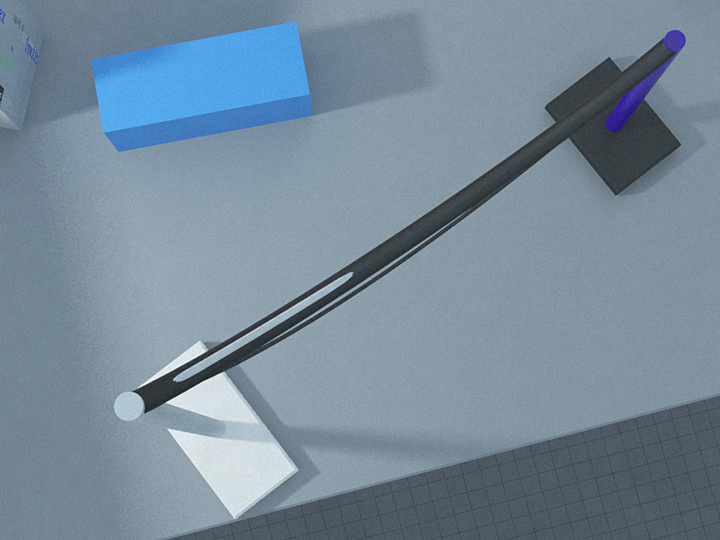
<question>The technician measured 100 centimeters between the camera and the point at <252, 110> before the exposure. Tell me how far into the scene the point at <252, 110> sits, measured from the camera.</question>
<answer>100 centimeters</answer>
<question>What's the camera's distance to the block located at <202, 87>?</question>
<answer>98.8 centimeters</answer>
